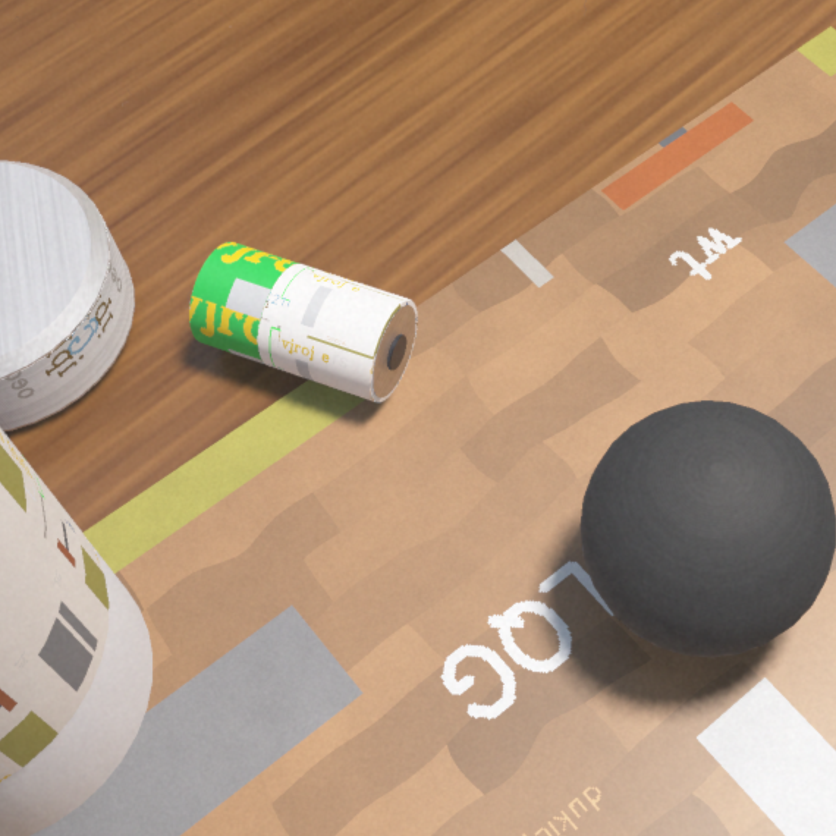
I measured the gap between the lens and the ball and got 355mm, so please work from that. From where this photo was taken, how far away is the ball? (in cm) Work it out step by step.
Distance from the camera: about 35.5 cm (given)
Answer: 35.5 cm
